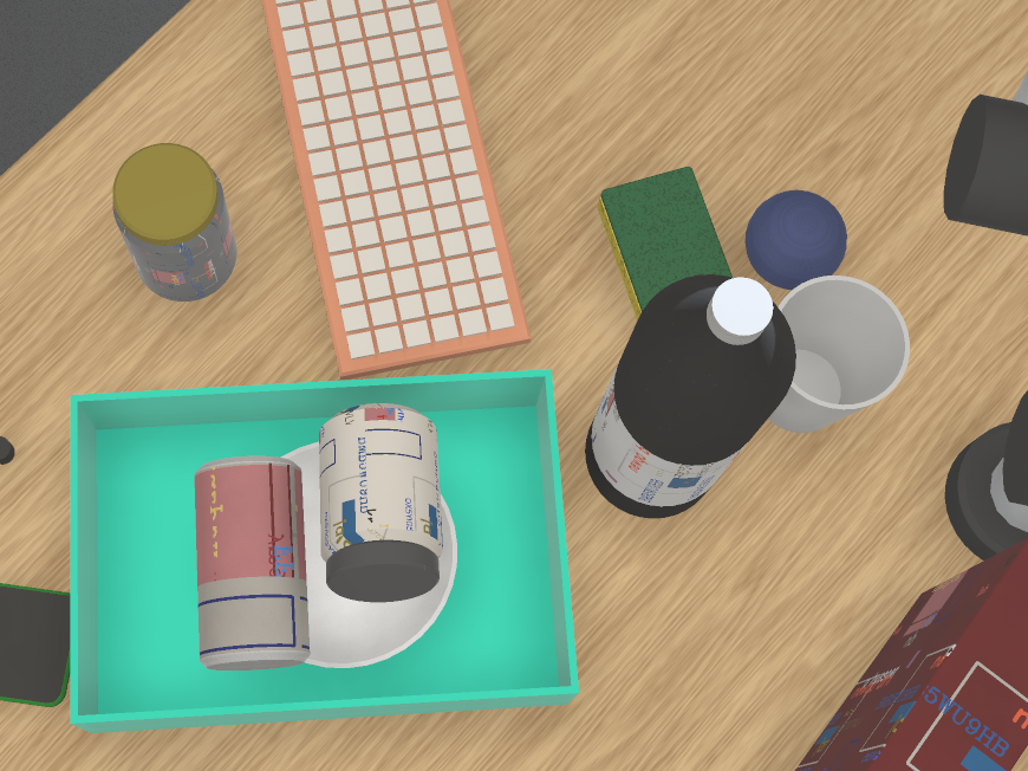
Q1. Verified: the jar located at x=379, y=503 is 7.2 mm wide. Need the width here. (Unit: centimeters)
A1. It looks closer to 7.2 centimetres, so I'd double-check that 7.2 mm.

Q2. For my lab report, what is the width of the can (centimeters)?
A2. 6.4 centimetres

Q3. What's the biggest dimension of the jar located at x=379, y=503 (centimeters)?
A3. 11.9 centimetres

